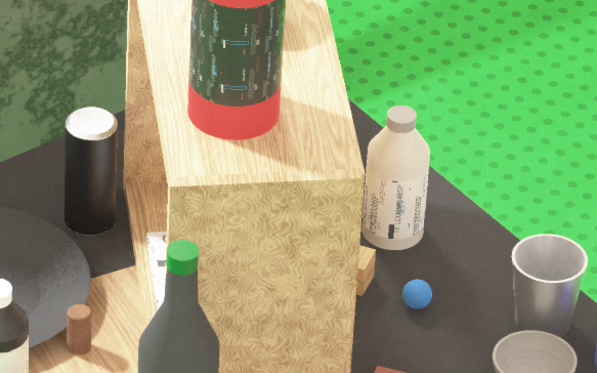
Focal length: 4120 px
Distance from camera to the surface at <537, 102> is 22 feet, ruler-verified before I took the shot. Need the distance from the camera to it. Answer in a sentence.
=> The surface at <537, 102> is at a depth of 22 feet.
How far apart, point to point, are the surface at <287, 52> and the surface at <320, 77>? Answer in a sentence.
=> In the real scene, the surface at <287, 52> and the surface at <320, 77> are separated by 0.2 feet, point to point.
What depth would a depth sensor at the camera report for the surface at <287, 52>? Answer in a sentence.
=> Seen from the camera, the surface at <287, 52> lies at a depth of 15.3 feet.
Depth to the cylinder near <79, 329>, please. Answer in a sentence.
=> The cylinder near <79, 329> has a depth from the camera of 15.6 feet.
